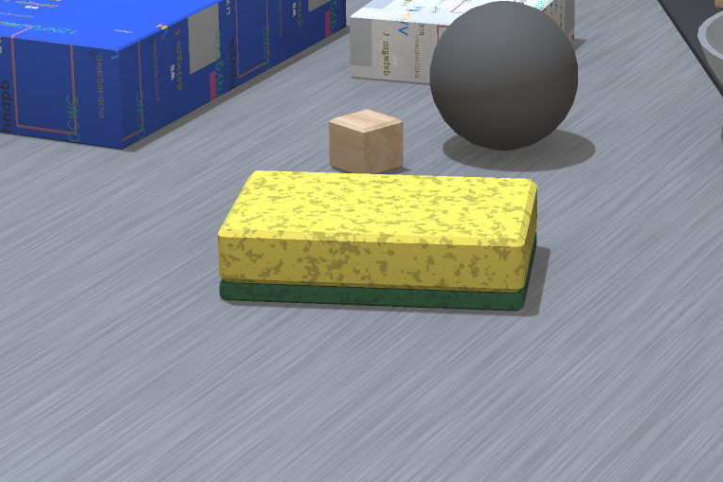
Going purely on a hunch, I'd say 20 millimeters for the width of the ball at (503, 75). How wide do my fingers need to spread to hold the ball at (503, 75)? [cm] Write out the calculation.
Depth ≈ 97.4 cm
Edge pixels: (430, 75), (577, 75)
Apparent span = 577 − 430 = 147 px
Focal length ≈ 2590 px
Physical span = depth × apparent span ÷ focal length = 97.4 × 147 ÷ 2590 = 5.5 cm
